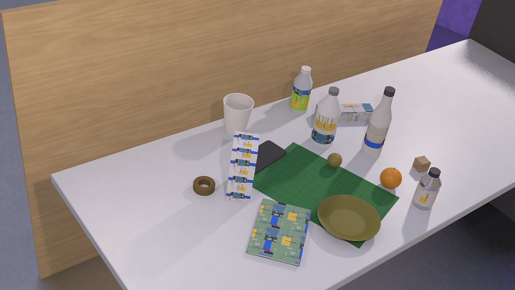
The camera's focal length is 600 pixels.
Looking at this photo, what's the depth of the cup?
1.75 metres
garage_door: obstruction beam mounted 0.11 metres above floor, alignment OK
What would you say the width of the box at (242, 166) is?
0.06 metres
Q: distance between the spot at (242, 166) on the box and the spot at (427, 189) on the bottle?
0.51 metres
